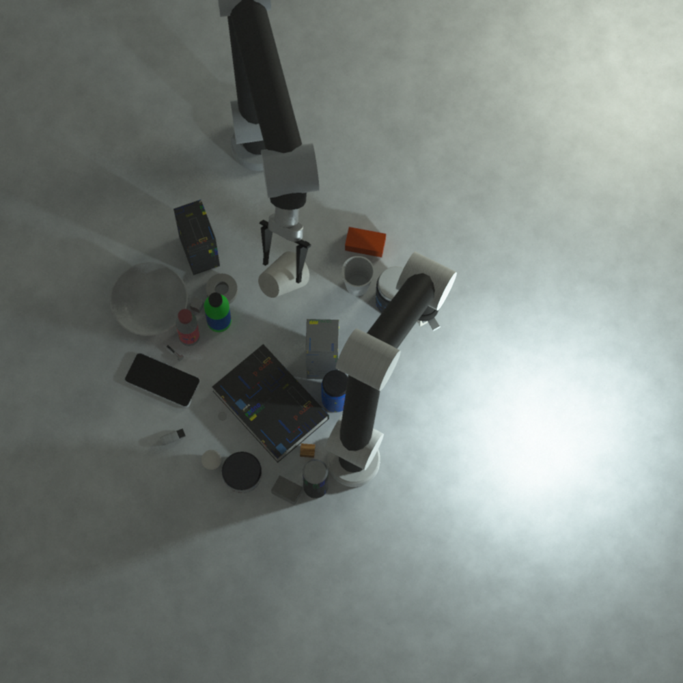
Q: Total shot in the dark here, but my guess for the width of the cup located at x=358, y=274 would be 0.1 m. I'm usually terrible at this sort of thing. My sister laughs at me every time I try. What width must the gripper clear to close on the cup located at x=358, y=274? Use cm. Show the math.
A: Distance from the camera ≈ 431.7 cm
Edges: (342, 275), (373, 275)
Span in pixels = 373 - 342 = 31 px
Focal length ≈ 1960 px
True span = distance from the camera · span in pixels / focal length = 431.7 · 31 / 1960 = 6.8 cm
